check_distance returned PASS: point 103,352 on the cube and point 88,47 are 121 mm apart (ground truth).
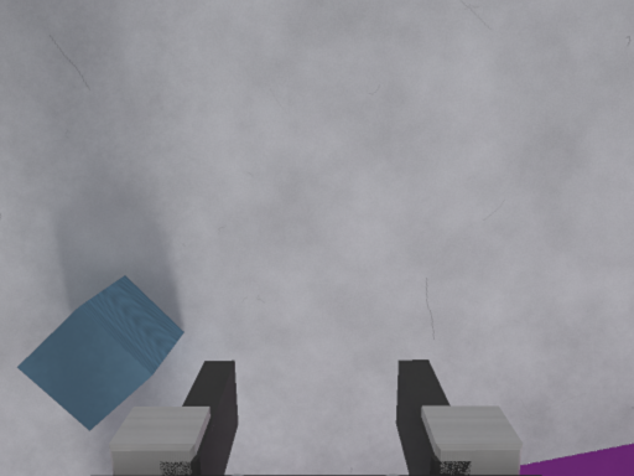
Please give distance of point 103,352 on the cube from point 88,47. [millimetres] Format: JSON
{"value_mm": 121}

